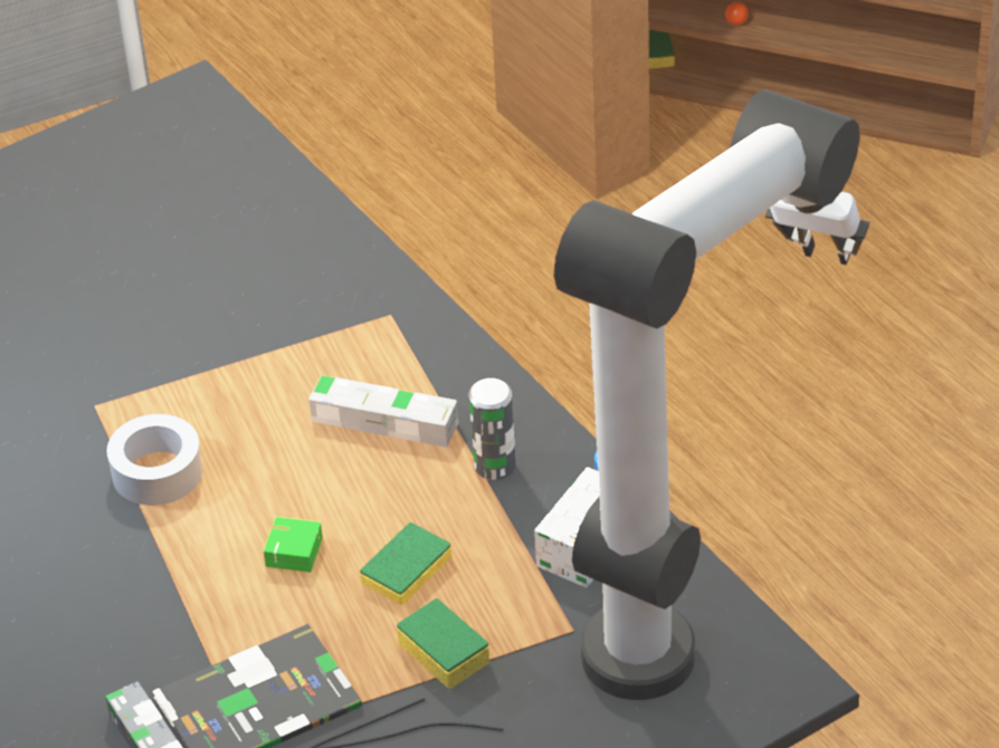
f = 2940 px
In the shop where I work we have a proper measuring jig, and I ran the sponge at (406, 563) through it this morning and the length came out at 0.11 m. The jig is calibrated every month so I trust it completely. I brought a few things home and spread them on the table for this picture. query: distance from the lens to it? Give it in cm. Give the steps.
Actual span ≈ 11.0 cm, as given
Endpoints: (376, 592), (434, 534)
Span in pixels = √((434 - 376)² + (592 - 534)²) = 82 px
Depth = focal length × actual span / span in pixels = 2940 × 11.0 / 82 = 394.4 cm
